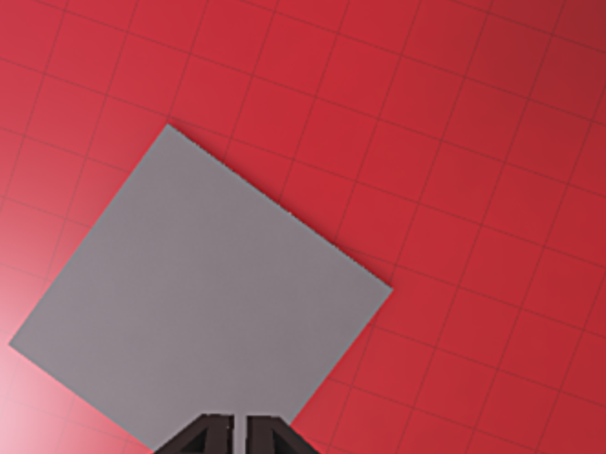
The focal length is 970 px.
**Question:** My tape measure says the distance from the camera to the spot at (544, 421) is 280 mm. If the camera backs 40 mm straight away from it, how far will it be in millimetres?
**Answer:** 320 mm

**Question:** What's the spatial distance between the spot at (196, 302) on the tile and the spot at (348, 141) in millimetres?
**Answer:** 62 mm

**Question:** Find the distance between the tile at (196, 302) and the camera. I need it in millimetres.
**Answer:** 270 mm

